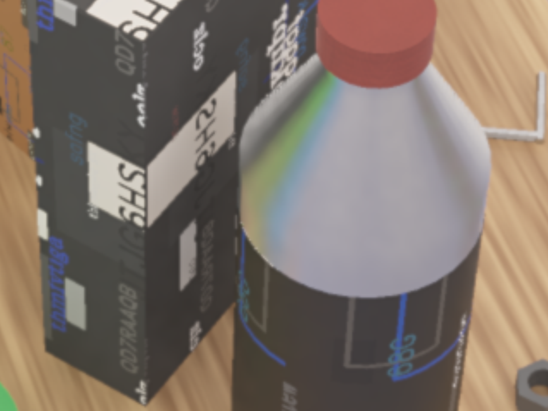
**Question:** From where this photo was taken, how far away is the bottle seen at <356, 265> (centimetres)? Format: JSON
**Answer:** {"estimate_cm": 73.3}

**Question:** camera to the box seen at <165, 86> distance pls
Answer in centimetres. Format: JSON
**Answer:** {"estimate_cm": 75.6}

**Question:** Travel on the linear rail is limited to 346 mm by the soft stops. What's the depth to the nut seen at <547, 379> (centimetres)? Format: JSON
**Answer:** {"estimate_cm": 85.9}

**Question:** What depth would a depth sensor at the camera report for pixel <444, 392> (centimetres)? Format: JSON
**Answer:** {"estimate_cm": 79.5}

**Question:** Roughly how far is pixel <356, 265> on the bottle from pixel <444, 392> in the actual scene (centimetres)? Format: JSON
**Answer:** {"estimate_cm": 7.8}

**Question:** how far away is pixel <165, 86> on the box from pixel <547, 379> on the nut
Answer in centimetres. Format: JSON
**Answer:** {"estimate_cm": 17.4}

